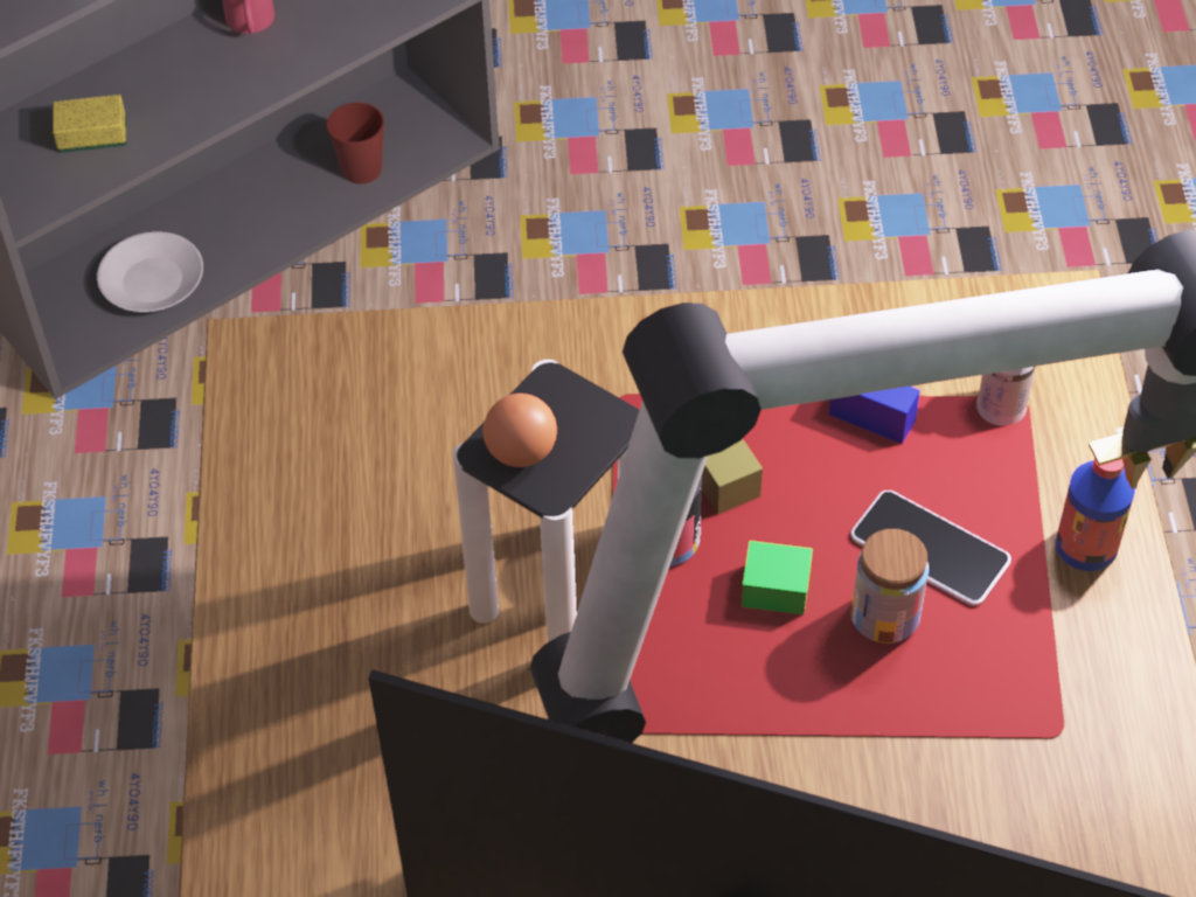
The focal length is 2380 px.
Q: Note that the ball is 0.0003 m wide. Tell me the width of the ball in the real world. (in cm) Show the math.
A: 0.0003 m can't be right, so I'll go by the picture.
Depth ≈ 213.8 cm
Edges: (484, 430), (555, 430)
Apparent size = 555 − 484 = 71 px
Physical size = depth × apparent size ÷ focal length = 213.8 × 71 ÷ 2380 = 6.4 cm
